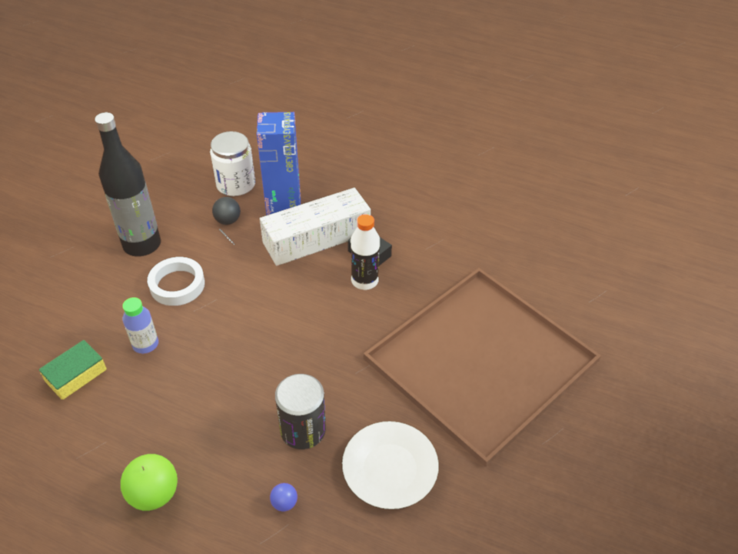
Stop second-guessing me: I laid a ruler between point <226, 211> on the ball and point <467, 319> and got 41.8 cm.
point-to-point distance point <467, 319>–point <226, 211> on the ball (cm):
41.8
